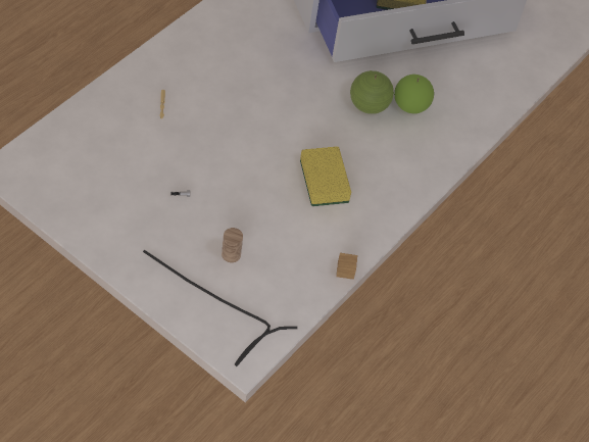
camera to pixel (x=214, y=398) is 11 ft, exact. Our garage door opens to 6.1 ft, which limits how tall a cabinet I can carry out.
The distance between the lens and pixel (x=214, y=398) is 11 ft.
